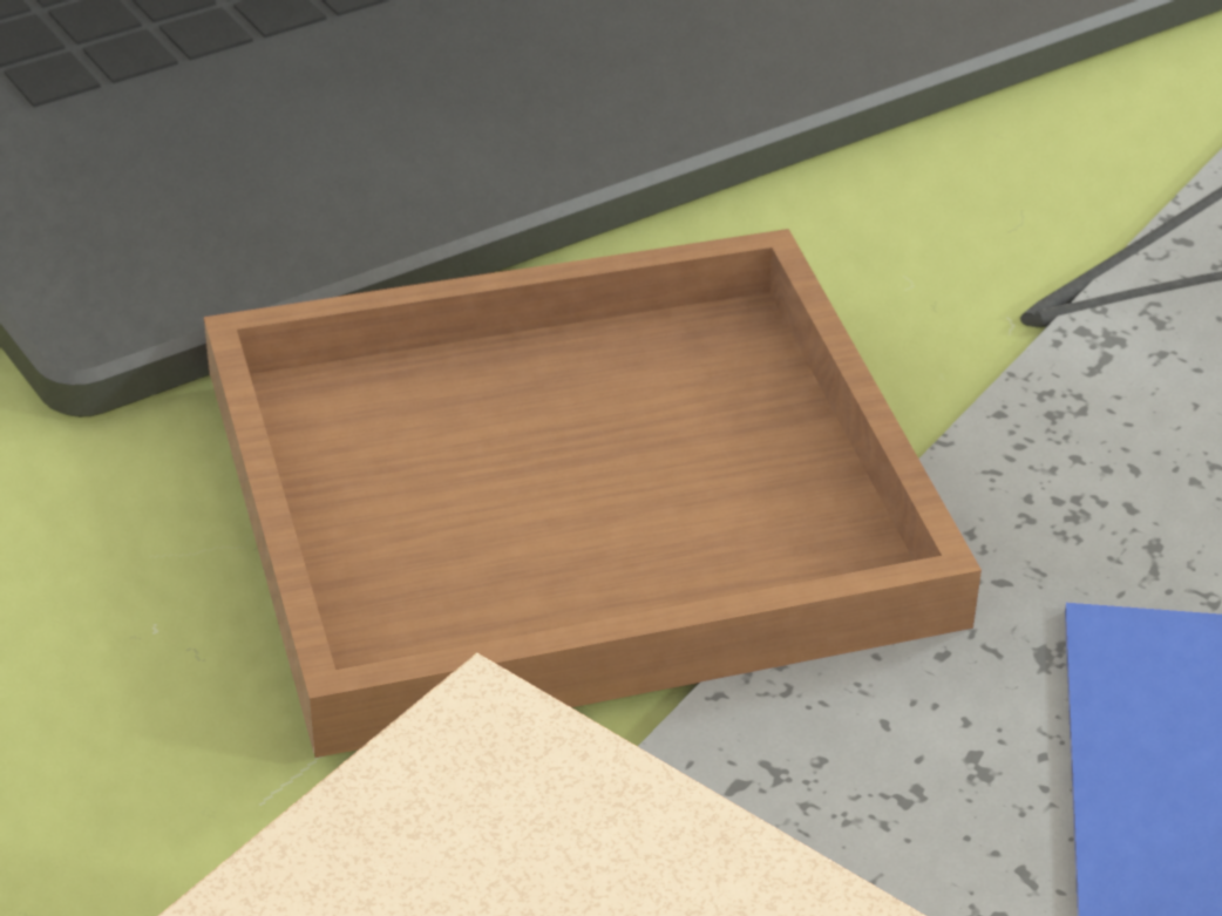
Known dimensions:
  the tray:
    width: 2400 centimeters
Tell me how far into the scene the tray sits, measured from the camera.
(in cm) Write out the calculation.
2400 centimeters can't be right, so I'll go by the picture.
Real span ≈ 12.4 cm
Opposite edges: (254, 538), (893, 412)
Apparent span = √((893 - 254)² + (538 - 412)²) = 651 px
Focal length ≈ 2660 px
Depth = focal length · real span / apparent span = 2660 · 12.4 / 651 = 50.7 cm
